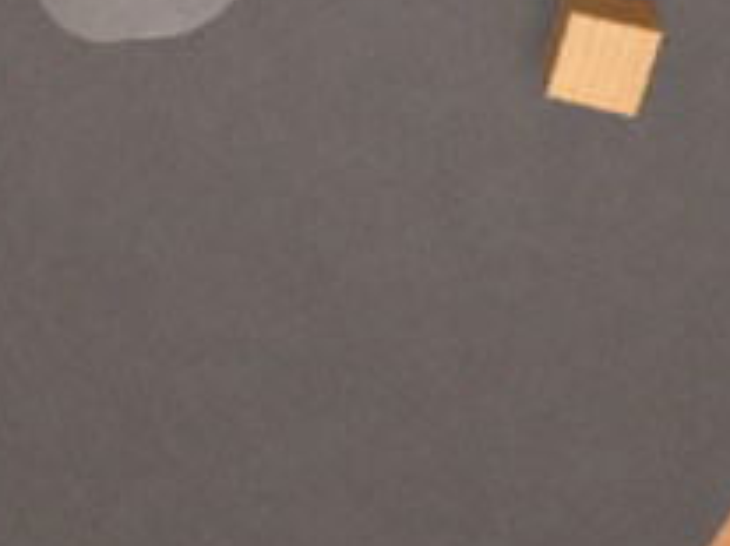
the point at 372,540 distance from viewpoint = 615 millimetres
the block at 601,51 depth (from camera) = 492 millimetres
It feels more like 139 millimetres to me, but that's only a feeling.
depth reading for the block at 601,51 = 492 millimetres
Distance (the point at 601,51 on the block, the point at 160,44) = 139 millimetres
